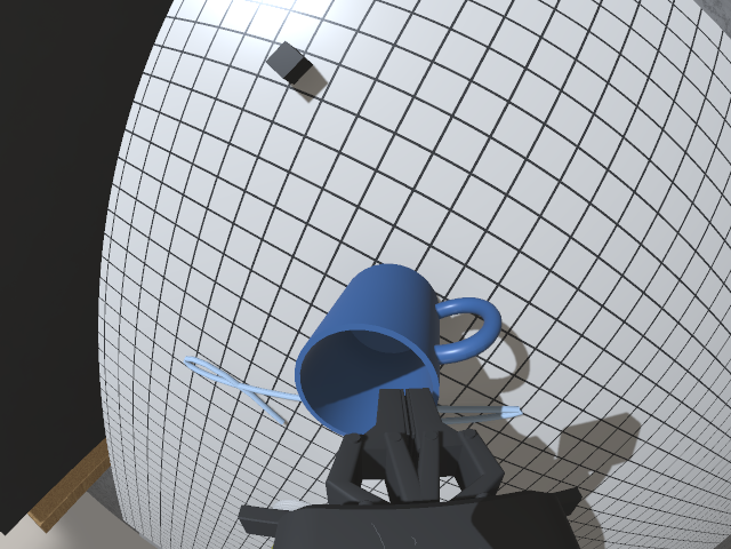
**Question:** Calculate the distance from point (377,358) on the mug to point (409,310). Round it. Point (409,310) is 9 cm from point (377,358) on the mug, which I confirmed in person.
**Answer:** 9 cm

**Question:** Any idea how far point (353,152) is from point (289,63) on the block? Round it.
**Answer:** 8 cm

